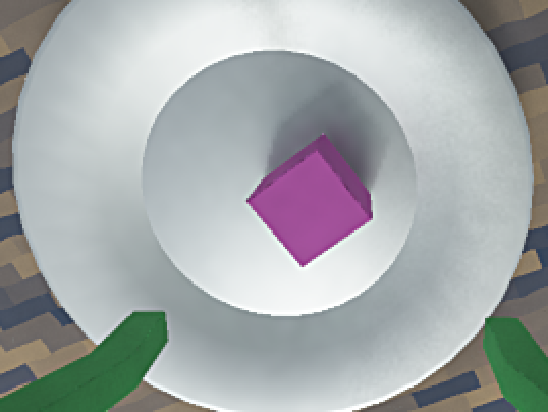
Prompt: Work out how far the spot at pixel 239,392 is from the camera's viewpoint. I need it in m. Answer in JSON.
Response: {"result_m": 0.274}

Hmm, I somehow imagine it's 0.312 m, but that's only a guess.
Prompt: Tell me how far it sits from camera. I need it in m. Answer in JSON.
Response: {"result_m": 0.274}

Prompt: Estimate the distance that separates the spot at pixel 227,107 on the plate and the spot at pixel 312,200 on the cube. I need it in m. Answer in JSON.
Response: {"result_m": 0.072}

